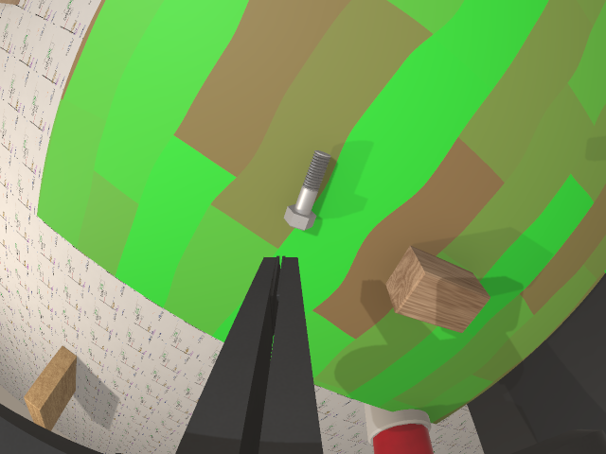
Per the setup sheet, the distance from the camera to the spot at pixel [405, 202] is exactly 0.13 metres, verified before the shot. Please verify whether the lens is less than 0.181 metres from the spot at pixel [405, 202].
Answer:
Yes.
